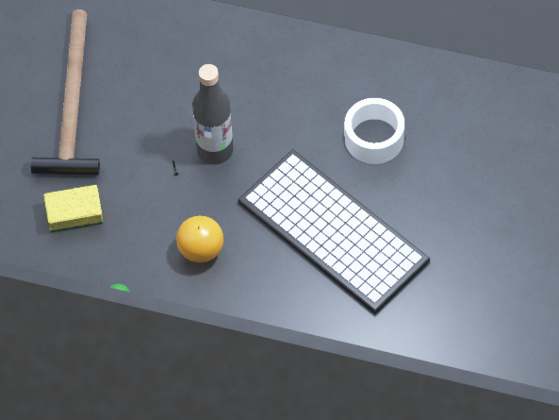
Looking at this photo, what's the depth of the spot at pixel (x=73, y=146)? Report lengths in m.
~4.3 m
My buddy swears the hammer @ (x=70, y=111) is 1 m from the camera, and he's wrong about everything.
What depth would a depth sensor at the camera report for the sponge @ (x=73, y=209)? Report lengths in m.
~4.2 m
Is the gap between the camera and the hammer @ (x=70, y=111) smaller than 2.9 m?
no
